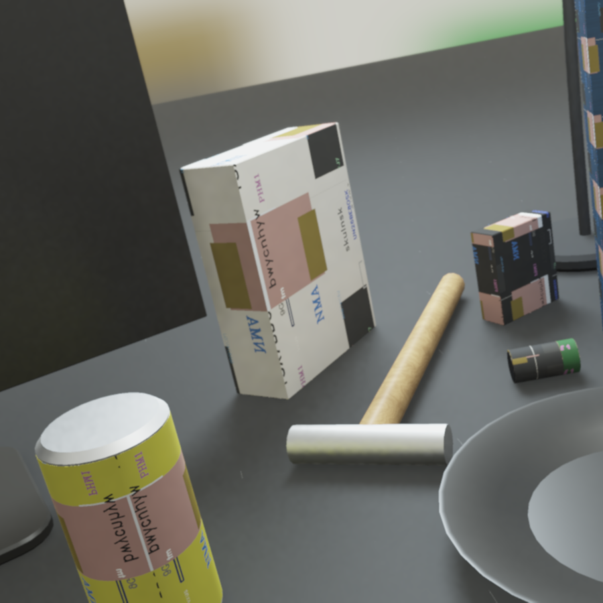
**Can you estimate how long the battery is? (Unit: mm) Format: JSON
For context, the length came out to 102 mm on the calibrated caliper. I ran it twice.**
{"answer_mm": 102}

